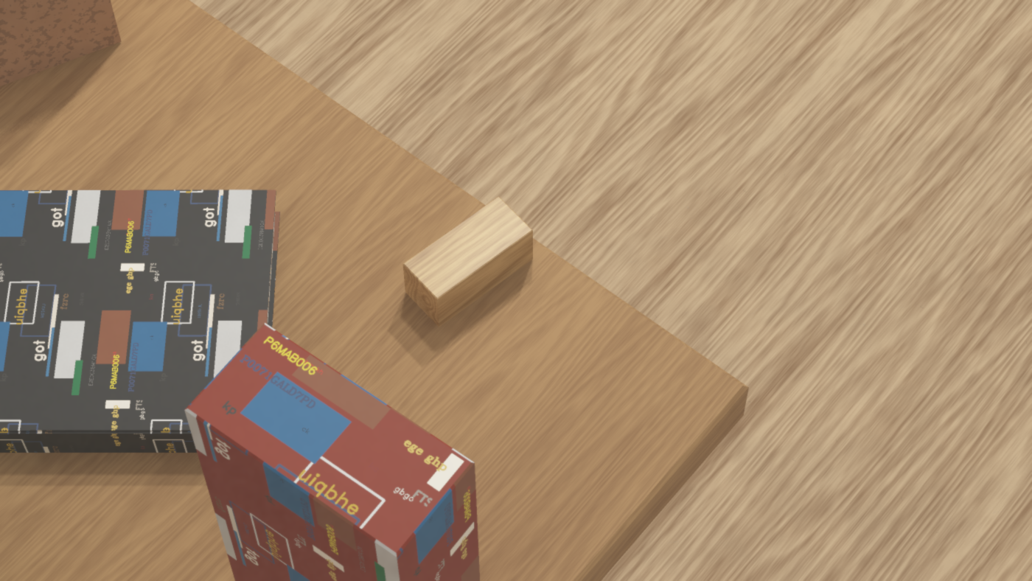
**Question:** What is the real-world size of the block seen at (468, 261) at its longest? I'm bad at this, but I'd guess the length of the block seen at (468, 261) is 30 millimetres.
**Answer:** 58 millimetres

